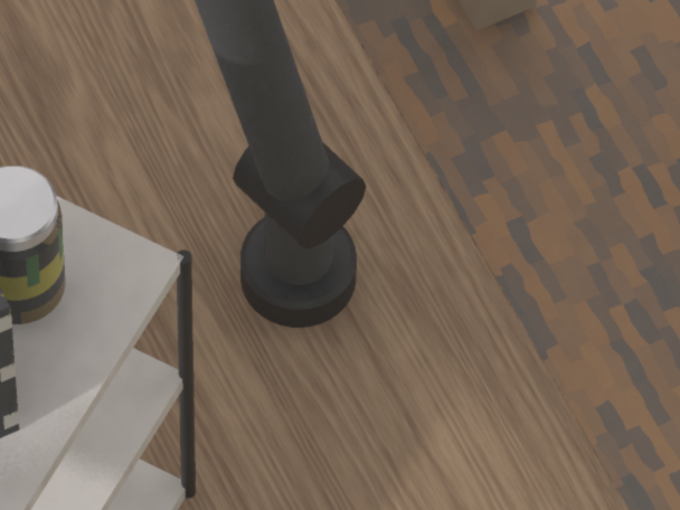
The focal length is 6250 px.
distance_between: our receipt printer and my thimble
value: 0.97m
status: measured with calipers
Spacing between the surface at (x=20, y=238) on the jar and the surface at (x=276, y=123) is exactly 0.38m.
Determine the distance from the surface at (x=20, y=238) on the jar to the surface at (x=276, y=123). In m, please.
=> 0.38m
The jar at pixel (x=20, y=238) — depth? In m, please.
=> It's 5.29m away.
